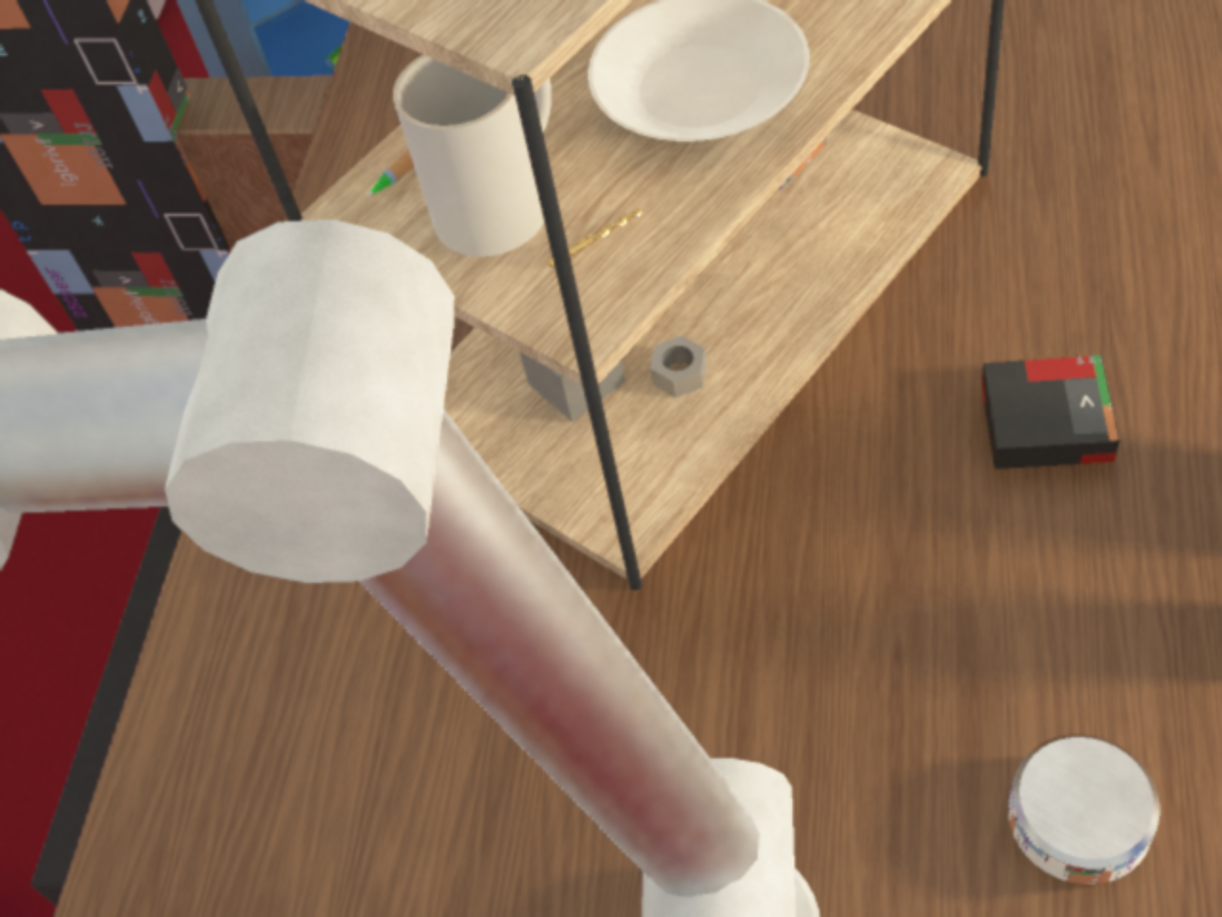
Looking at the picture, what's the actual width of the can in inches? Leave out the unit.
3.3
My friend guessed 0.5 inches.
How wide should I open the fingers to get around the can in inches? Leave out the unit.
3.3
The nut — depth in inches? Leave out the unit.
46.1
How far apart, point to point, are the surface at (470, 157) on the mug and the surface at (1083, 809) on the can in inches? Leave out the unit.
20.8
